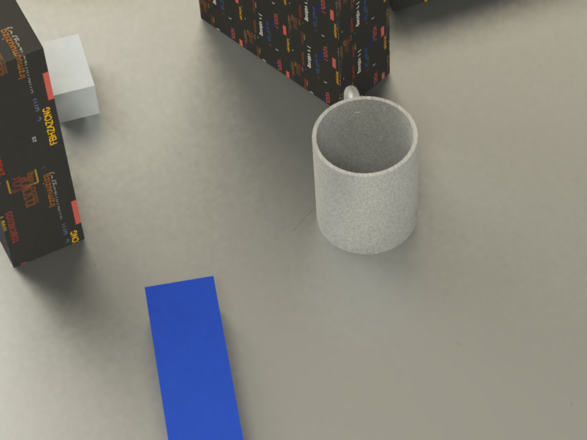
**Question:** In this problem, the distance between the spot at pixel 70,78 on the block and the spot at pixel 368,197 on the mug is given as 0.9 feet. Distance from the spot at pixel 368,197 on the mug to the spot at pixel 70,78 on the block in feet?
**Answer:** 0.9 feet

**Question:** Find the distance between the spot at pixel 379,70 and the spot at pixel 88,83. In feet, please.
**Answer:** 0.7 feet

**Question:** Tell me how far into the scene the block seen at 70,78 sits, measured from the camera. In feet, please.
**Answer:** 4.9 feet

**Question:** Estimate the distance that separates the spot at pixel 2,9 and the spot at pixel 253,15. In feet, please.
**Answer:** 0.9 feet

